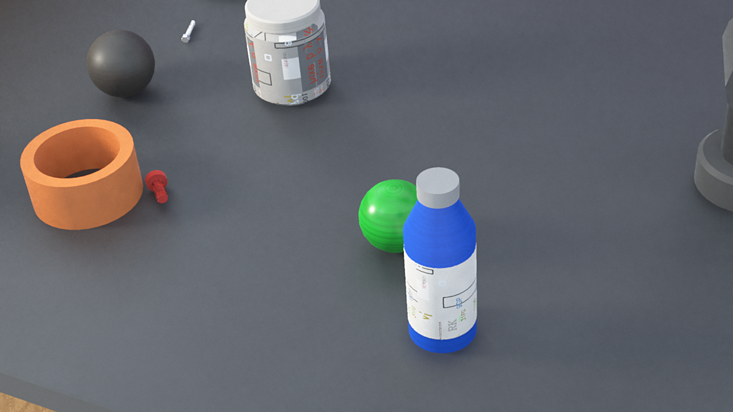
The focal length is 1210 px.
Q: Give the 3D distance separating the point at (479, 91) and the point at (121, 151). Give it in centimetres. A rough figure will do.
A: 35 cm
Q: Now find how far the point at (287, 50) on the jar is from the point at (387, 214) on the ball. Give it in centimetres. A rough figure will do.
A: 24 cm
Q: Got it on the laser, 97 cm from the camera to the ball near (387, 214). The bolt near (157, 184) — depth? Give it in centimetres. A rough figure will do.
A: 108 cm
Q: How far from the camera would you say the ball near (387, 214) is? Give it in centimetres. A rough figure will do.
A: 97 cm
